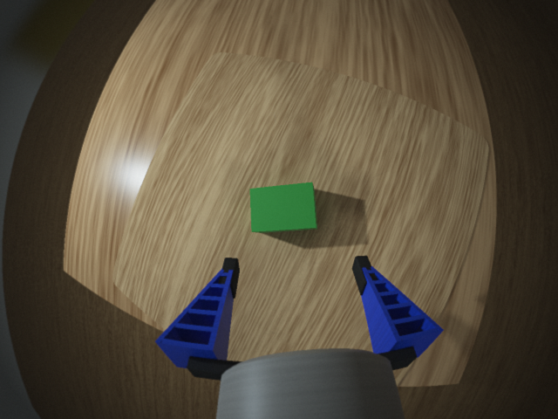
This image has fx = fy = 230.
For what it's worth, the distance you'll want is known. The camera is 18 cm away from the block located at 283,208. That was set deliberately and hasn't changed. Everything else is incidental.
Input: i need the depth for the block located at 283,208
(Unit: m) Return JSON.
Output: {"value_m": 0.18}
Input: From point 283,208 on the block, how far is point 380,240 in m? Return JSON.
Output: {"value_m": 0.086}
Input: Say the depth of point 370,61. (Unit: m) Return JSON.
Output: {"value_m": 0.207}
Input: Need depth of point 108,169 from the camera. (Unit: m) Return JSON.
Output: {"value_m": 0.267}
